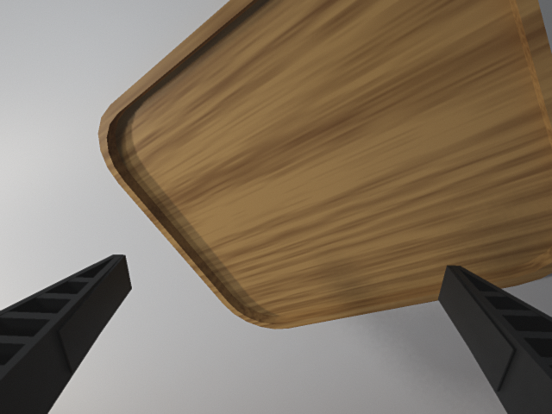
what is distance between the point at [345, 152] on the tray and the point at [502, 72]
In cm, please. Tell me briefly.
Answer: approx 7.2 centimetres
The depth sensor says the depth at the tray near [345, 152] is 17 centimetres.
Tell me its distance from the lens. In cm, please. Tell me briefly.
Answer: From what you told me, 17 centimetres.
